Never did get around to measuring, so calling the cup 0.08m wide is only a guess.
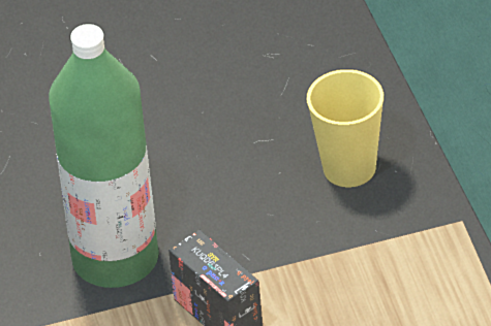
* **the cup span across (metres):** 0.07
